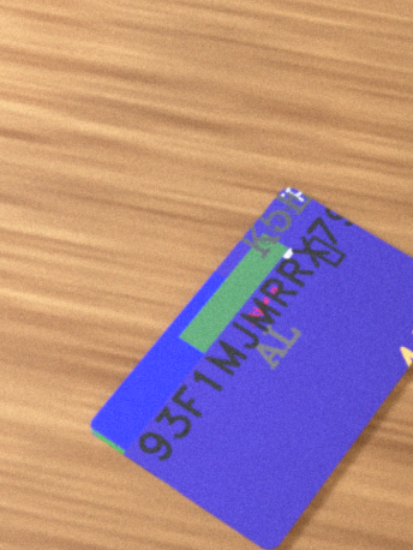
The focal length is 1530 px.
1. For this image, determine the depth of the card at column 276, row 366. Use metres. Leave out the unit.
0.373
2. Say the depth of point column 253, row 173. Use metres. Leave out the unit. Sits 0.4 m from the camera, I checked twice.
0.4
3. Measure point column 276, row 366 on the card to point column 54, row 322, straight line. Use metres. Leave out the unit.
0.056
